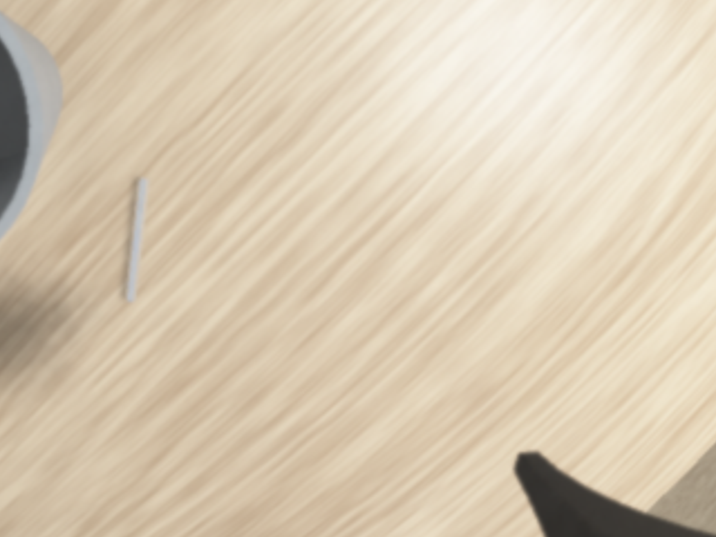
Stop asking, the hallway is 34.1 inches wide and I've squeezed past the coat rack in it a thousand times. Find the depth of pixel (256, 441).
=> 10.4 inches.
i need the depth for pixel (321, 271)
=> 9.6 inches.
